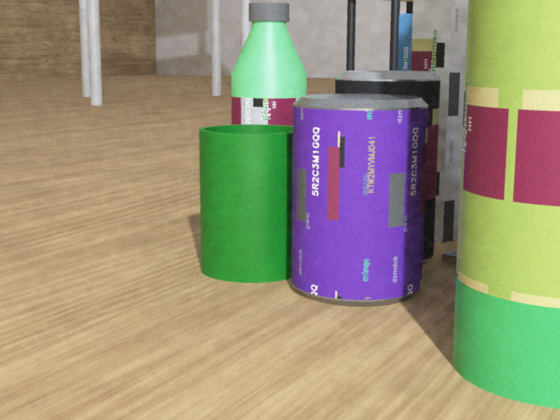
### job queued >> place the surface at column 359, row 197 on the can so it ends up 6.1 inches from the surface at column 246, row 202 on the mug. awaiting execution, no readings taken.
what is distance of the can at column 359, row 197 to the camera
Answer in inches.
17.4 inches

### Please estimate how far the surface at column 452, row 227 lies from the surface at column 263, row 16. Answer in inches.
8.1 inches

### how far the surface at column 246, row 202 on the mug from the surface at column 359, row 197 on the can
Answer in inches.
3.1 inches

